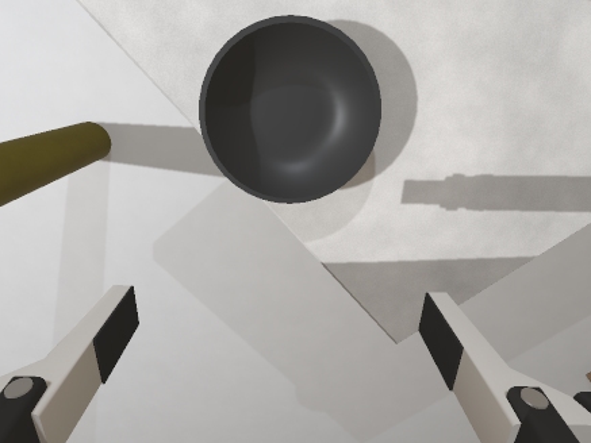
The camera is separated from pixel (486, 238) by 23.9 centimeters.
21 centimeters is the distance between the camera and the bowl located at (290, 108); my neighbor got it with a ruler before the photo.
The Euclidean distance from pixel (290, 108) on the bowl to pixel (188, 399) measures 127 centimeters.
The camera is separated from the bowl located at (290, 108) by 21 centimeters.
